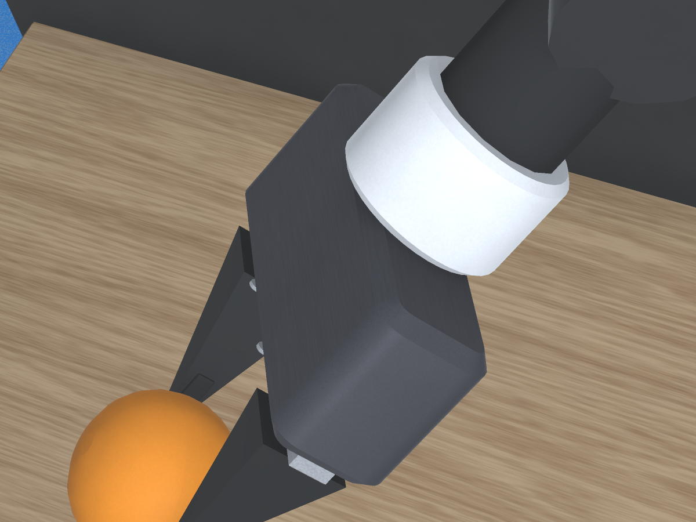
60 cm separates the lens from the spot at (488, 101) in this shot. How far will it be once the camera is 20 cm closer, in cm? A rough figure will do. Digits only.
40
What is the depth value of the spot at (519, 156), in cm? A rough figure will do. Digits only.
60
